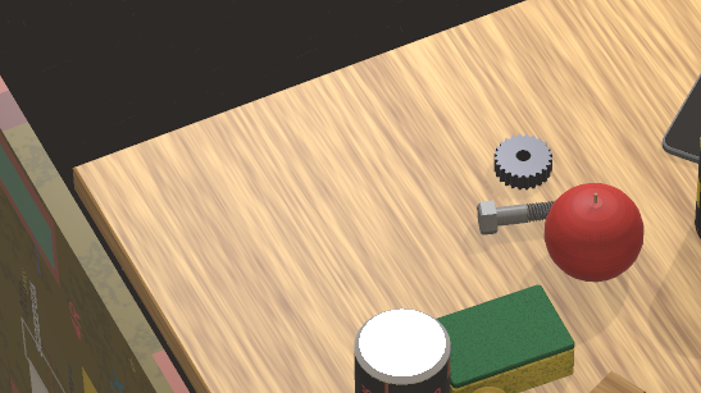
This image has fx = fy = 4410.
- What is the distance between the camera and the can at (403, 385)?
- 3.36 m
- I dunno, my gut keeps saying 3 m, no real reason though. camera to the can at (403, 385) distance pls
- 3.36 m
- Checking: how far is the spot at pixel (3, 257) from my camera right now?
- 3.31 m
